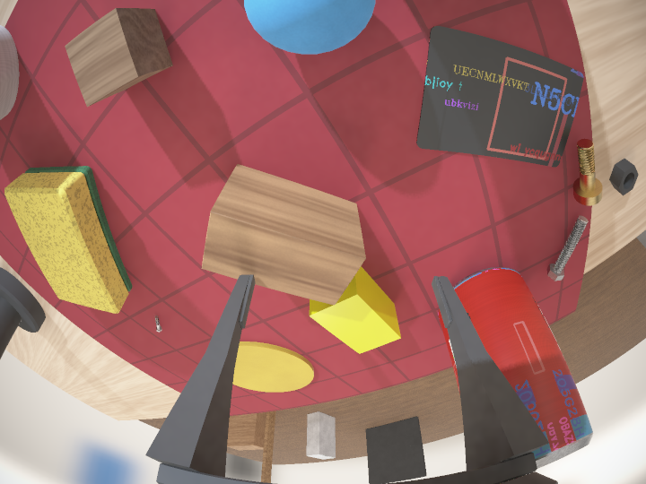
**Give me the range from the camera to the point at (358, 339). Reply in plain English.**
Seen from the camera, the point at (358, 339) lies at a depth of 0.166 meters.

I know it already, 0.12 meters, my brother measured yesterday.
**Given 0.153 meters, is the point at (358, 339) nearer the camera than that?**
Yes

